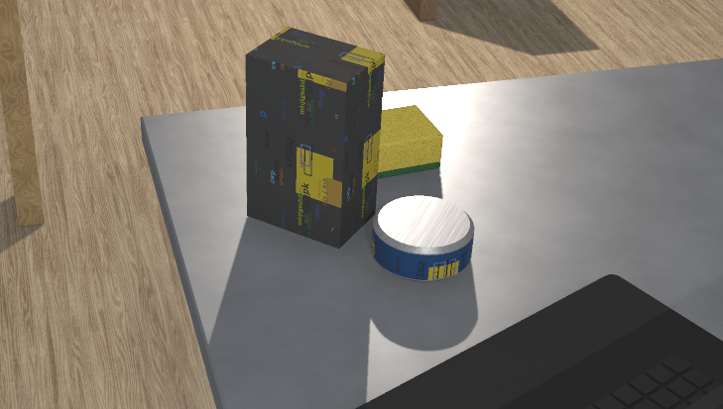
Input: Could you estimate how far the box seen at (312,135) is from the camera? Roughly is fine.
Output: about 38 inches
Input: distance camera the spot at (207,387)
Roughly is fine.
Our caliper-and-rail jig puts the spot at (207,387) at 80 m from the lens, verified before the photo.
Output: It looks closer to 80 inches, so I'd double-check that 80 m.
